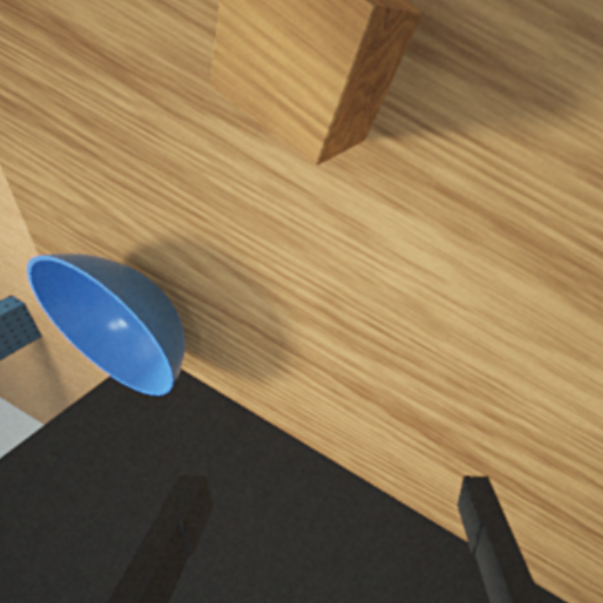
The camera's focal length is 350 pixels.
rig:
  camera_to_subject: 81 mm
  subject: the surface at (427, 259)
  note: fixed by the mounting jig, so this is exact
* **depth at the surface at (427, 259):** 81 mm
